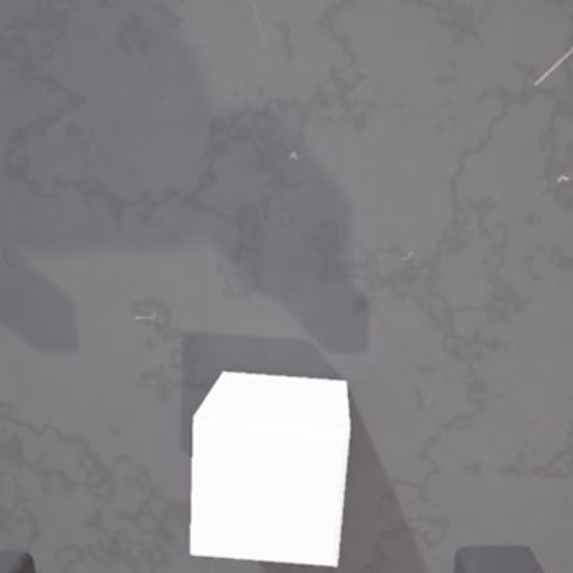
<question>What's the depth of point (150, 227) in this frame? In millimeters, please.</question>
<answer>152</answer>
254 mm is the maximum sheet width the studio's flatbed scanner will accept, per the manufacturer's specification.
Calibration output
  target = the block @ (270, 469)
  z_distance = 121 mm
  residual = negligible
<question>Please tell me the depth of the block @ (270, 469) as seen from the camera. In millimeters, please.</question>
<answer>121</answer>
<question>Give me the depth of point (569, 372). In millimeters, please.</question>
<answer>148</answer>
